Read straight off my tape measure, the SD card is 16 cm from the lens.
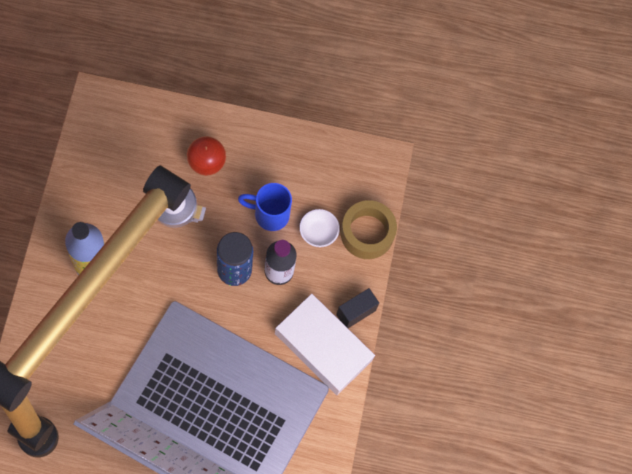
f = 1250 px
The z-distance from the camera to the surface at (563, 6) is 349 cm.
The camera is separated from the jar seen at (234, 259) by 232 cm.
